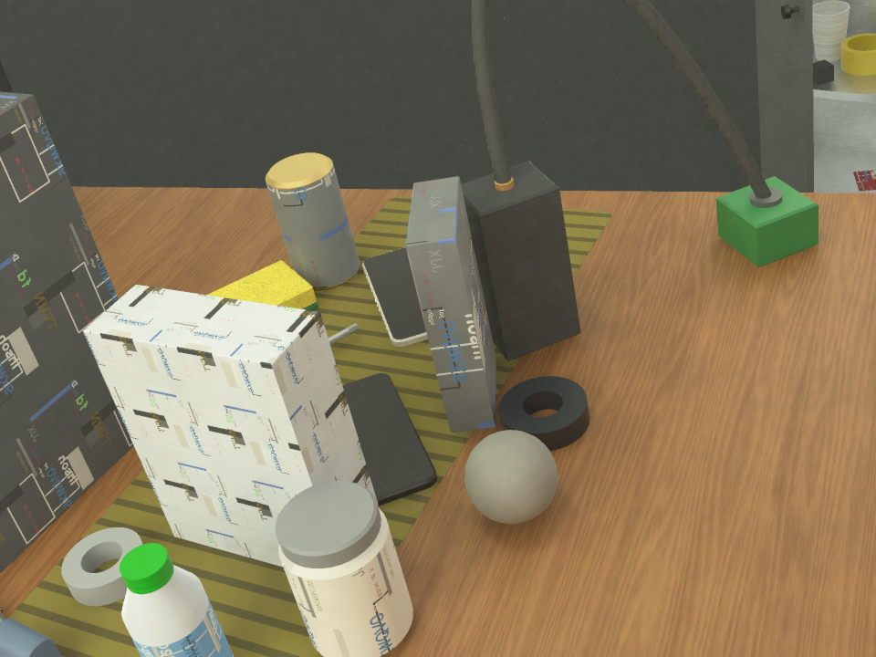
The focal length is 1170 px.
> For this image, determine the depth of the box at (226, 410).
77 centimeters
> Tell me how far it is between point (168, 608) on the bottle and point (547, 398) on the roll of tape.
35.6 centimeters
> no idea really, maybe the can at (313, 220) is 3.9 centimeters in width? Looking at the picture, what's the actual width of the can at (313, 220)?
6.5 centimeters
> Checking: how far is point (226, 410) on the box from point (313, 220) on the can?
37.6 centimeters
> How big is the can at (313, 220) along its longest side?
13.3 centimeters
